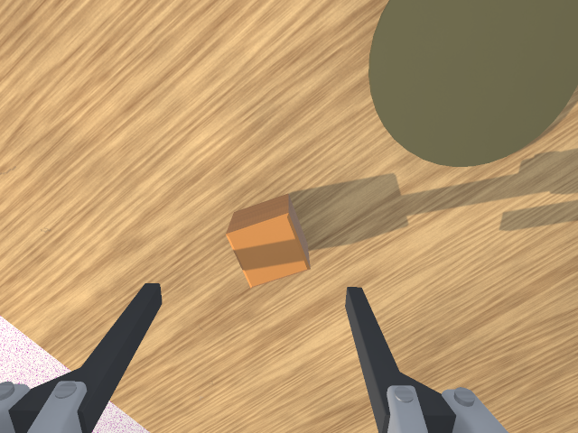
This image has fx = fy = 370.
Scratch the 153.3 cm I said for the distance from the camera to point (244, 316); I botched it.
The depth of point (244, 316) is 19.8 cm.
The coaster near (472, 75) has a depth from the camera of 15 cm.
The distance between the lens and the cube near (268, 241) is 15.1 cm.
